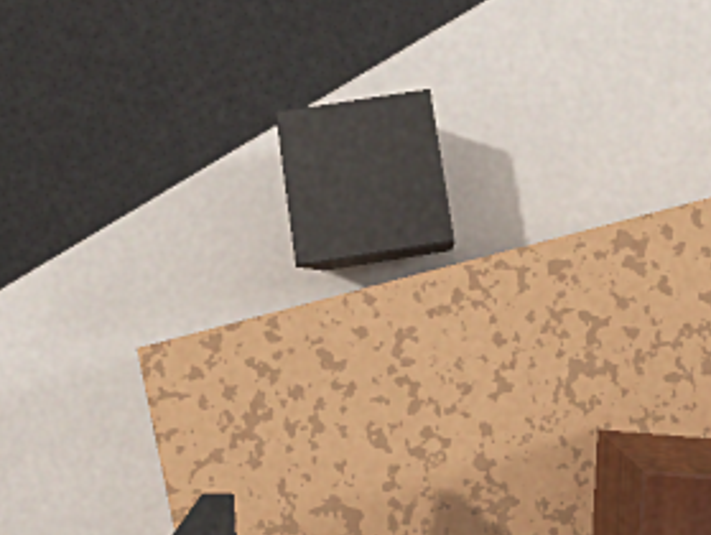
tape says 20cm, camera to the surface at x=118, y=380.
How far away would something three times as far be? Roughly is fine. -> Going by the figure you gave, it's 60cm.
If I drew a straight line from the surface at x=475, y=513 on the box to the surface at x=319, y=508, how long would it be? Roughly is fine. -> Straight line: 3cm.
